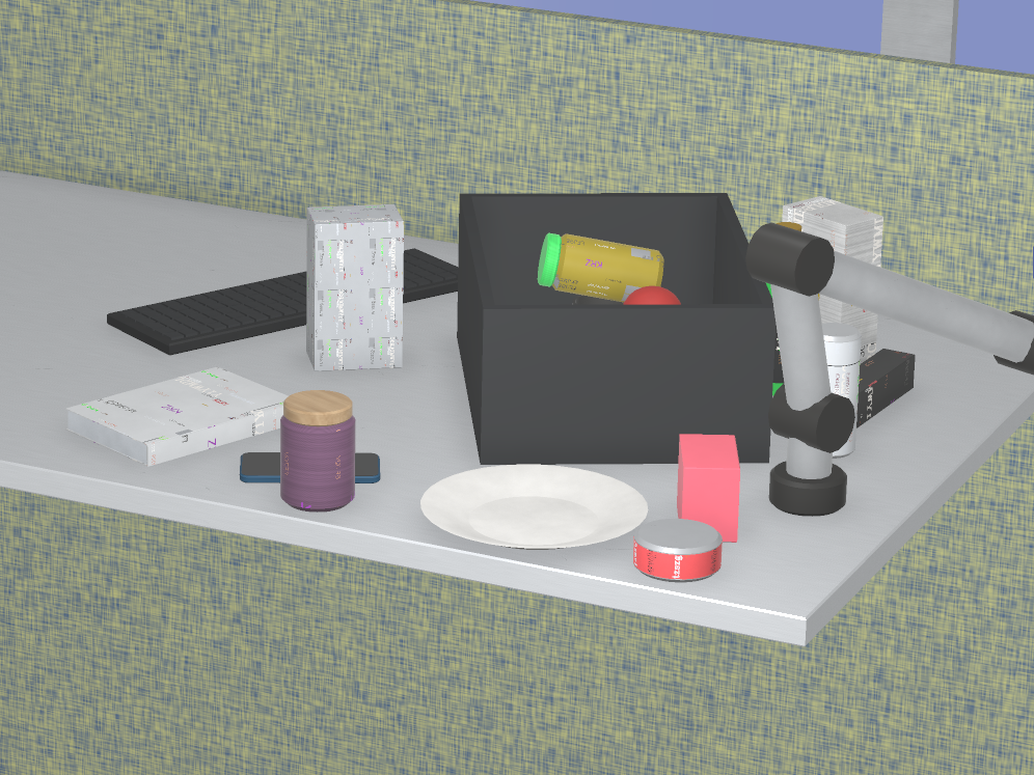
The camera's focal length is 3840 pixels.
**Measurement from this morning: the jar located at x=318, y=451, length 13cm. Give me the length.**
According to the information above, 13cm.

